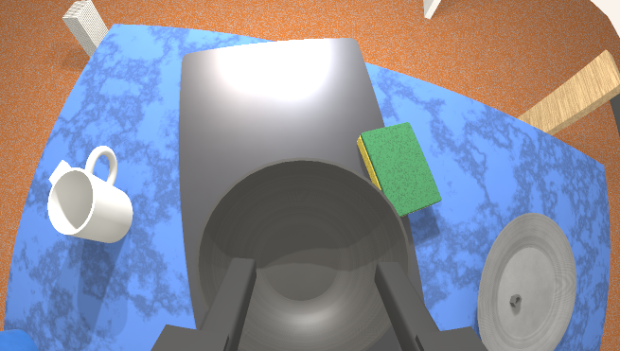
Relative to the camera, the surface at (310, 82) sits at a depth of 36.9 cm.
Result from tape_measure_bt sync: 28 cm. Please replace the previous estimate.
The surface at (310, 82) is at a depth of 28 cm.
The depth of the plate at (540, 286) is 24 cm.
